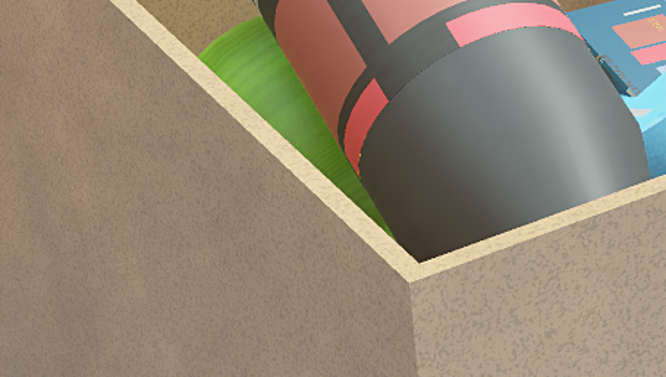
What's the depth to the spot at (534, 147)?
approx. 66.8 centimeters
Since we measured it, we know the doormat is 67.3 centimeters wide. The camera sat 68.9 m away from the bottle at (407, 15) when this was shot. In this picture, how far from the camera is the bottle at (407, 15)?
I think there's been a mix-up: it looks like 68.9 centimeters, not 68.9 m.
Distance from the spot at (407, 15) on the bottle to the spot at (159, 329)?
approx. 8.9 centimeters
